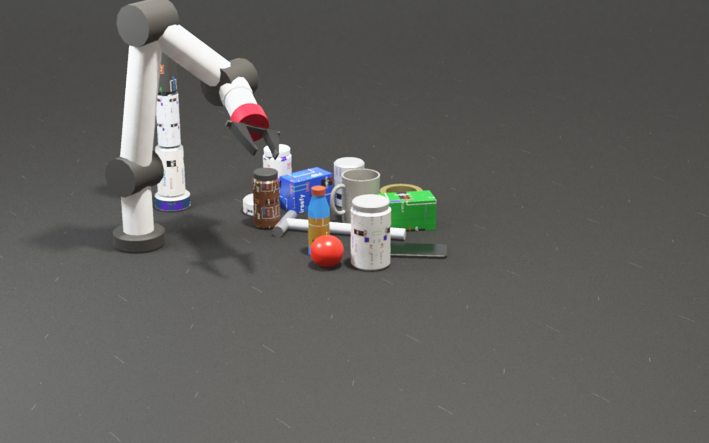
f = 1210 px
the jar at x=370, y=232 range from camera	257 centimetres.
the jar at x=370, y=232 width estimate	8 centimetres.
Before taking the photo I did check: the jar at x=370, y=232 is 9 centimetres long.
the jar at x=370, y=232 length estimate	9 centimetres.
